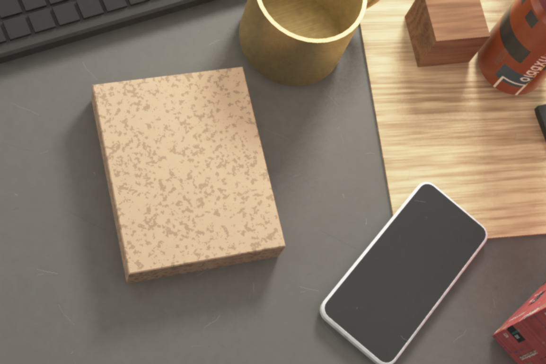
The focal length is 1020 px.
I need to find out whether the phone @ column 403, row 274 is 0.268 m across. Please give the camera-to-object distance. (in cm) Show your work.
Actual size ≈ 6.8 cm
Edge pixels: (369, 245), (439, 302)
Apparent size = √((439 − 369)² + (302 − 245)²) = 90 px
Distance = focal length × actual size / apparent size = 1020 × 6.8 / 90 = 77.1 cm
